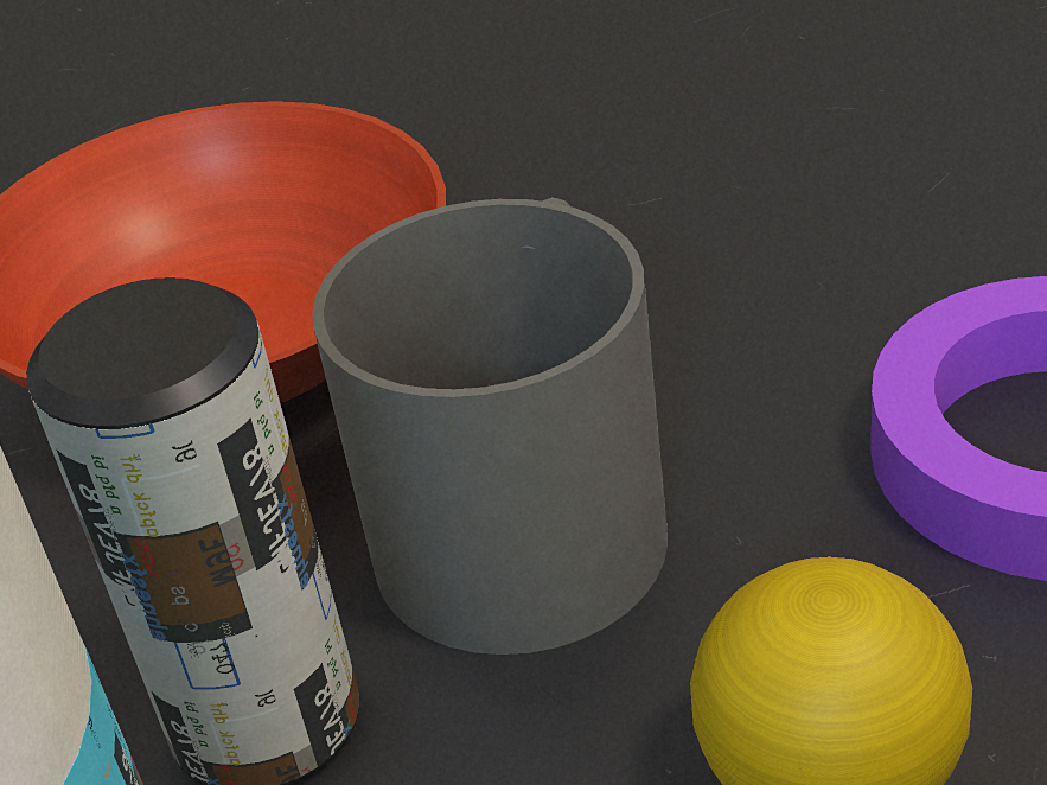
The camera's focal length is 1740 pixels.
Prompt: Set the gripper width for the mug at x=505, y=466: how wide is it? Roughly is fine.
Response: about 8 centimeters

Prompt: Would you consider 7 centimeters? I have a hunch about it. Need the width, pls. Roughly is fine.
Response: about 8 centimeters

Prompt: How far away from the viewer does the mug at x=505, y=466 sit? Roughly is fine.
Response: about 44 centimeters

